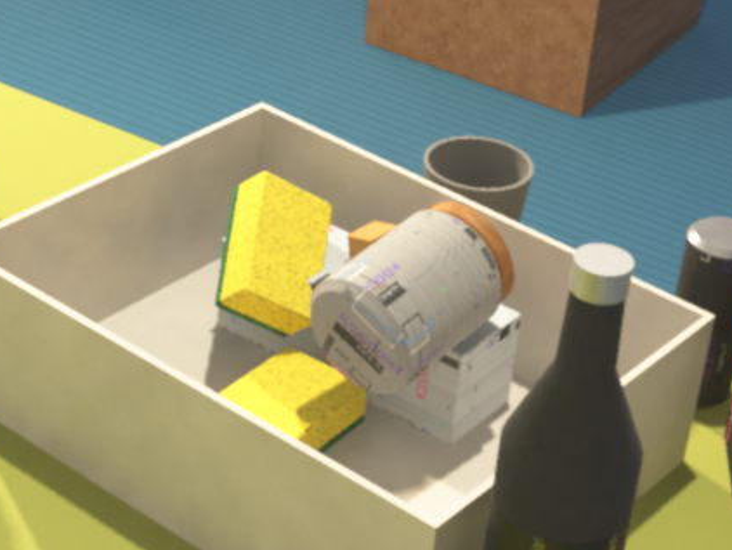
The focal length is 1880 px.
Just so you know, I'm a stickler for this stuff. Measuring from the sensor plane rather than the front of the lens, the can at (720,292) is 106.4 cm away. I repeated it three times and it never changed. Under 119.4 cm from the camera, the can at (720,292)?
yes
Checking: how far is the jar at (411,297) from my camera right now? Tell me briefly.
Relative to the camera, the jar at (411,297) sits at a depth of 97.3 cm.
